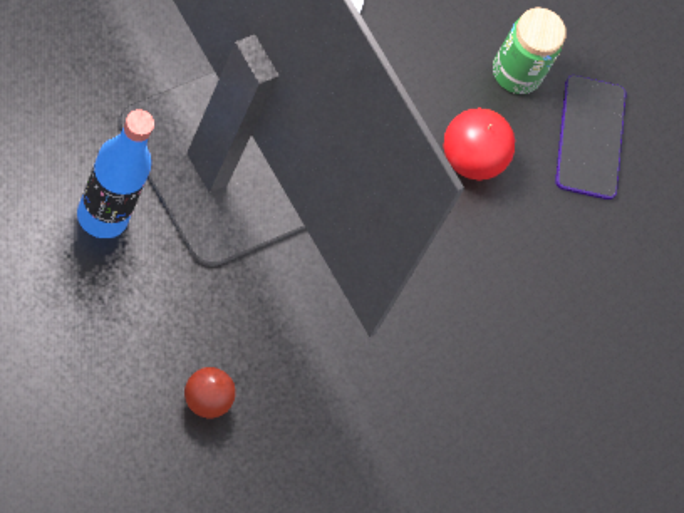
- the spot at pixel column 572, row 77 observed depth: 409 cm
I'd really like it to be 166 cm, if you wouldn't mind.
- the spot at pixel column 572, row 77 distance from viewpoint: 409 cm
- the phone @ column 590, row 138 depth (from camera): 406 cm
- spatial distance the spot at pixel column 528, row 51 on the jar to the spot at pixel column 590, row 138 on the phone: 15 cm
